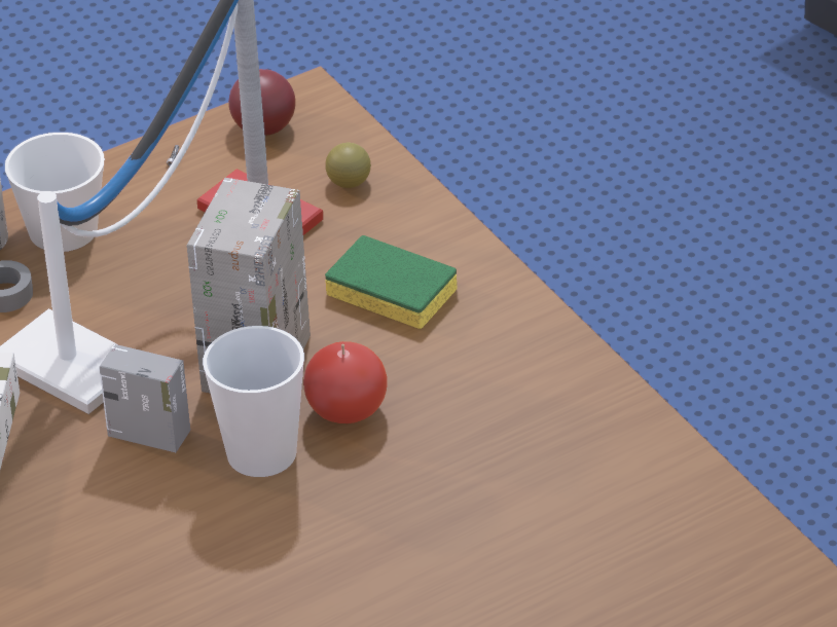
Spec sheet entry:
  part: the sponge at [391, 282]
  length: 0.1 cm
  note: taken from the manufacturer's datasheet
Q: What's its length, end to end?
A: About 0.1 m, going by the photo. Is 0.1 cm a typo?
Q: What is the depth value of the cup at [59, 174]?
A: About 3.3 m
